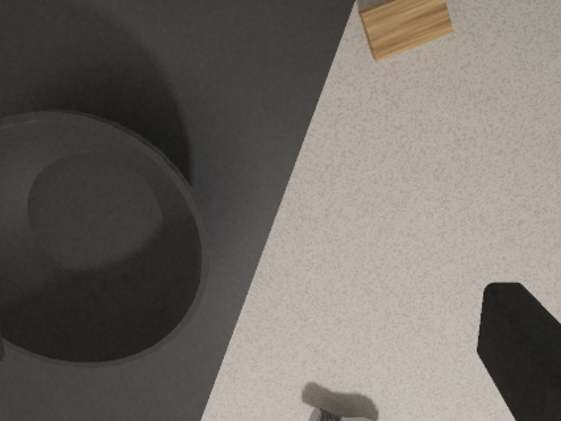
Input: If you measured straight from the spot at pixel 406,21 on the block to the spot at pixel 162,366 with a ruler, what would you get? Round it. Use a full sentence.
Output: The Euclidean distance from the spot at pixel 406,21 on the block to the spot at pixel 162,366 measures 8 inches.
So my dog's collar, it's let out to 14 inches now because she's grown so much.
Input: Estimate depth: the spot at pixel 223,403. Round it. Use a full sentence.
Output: The spot at pixel 223,403 is at a depth of 12 inches.
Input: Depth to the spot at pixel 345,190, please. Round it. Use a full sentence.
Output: The spot at pixel 345,190 is at a depth of 10 inches.
